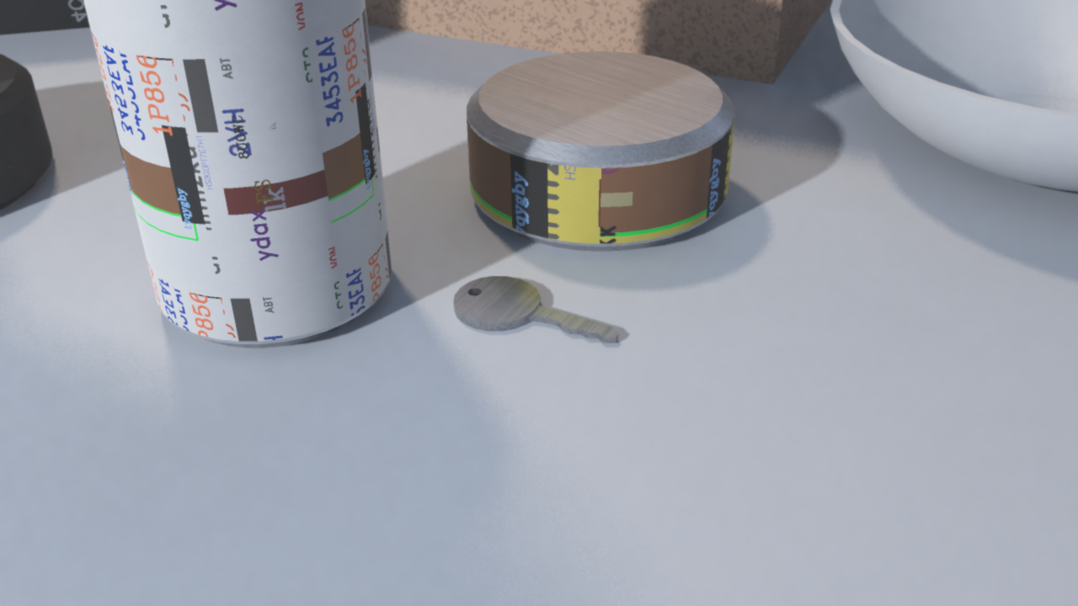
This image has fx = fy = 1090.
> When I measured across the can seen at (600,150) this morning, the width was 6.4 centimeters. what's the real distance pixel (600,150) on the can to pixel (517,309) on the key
Pixel (600,150) on the can and pixel (517,309) on the key are 4.2 centimeters apart.
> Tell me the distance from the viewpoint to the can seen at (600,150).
The camera sees the can seen at (600,150) at a depth of 24.7 centimeters.
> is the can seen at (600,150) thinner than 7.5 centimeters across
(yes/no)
yes
